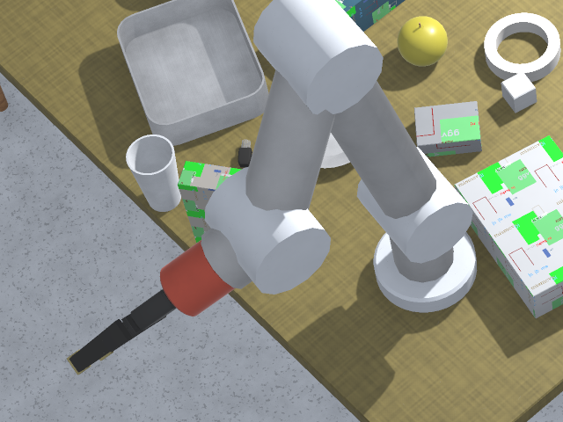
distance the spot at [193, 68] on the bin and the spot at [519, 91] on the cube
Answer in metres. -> Approx. 0.49 metres.
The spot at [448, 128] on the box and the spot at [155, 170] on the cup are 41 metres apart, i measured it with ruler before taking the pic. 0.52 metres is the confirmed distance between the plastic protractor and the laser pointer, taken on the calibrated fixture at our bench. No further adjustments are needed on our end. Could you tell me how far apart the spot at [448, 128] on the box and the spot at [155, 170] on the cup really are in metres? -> About 0.42 metres, going by the photo. Is 41 metres a typo?
